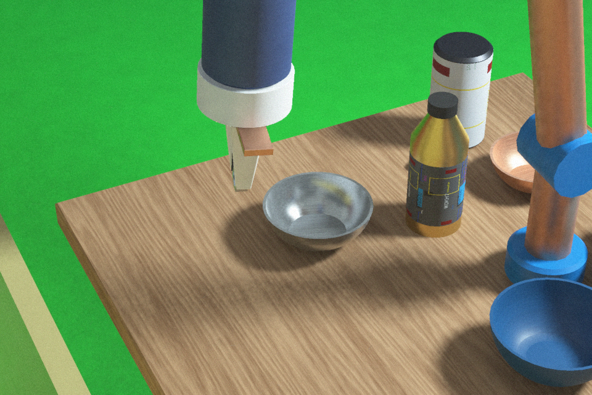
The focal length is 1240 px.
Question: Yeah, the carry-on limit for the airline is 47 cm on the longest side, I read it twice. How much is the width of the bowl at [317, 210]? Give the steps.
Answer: Depth ≈ 127.4 cm
Edges: (264, 211), (372, 211)
Apparent span = 372 − 264 = 108 px
True span = depth × apparent span ÷ focal length = 127.4 × 108 ÷ 1240 = 11.1 cm
